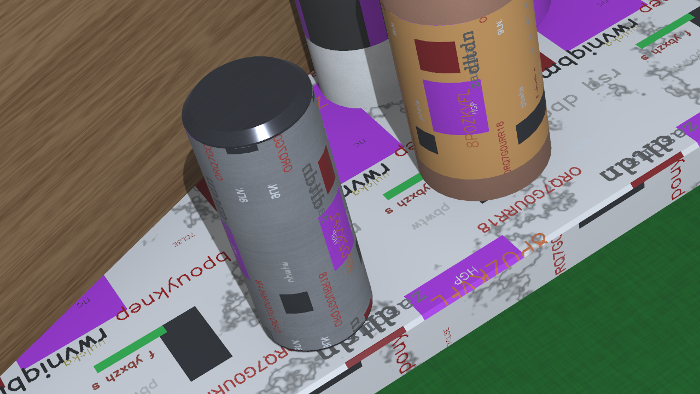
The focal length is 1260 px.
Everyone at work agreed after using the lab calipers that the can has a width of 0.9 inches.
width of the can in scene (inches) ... 0.9
